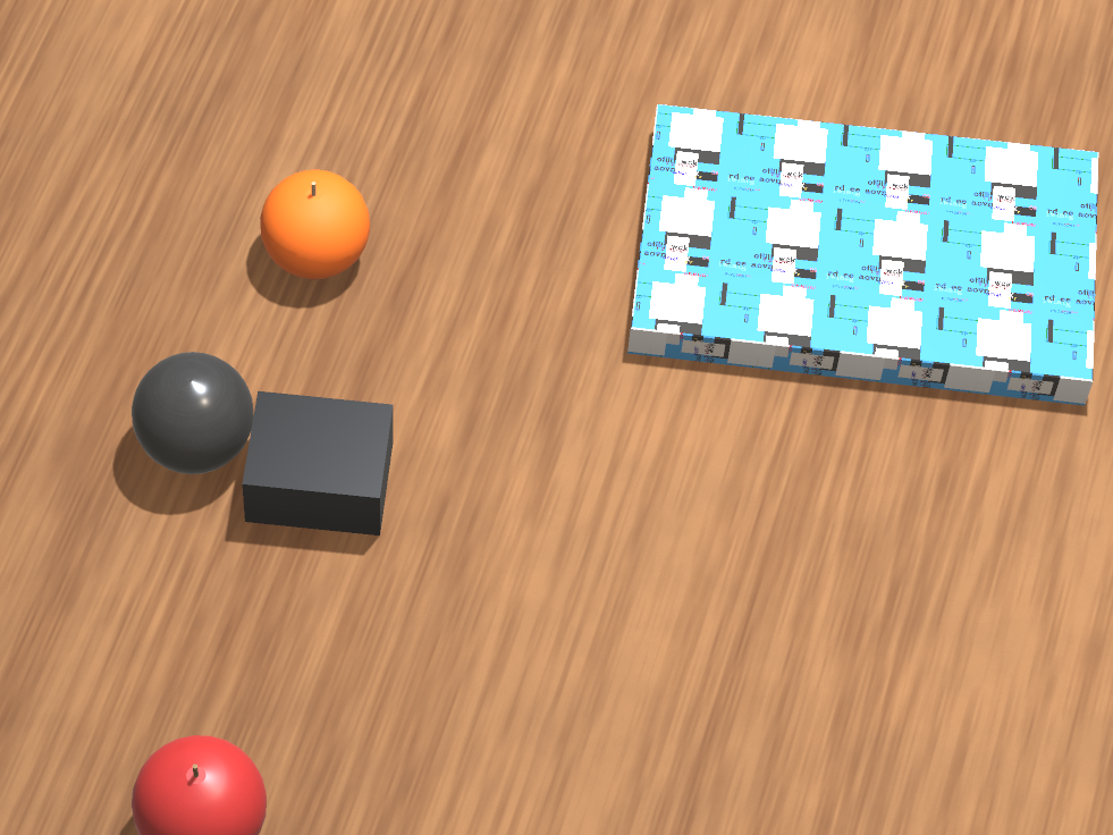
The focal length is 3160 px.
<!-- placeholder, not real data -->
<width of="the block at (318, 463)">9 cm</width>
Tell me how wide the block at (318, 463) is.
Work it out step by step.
Depth: about 170.1 cm
Edge pixels: (247, 455), (389, 470)
Size in pixels = sqrt((389 - 247)^2 + (470 - 455)^2) = 143 px
Real size = depth * size in pixels / focal length = 170.1 * 143 / 3160 = 7.7 cm
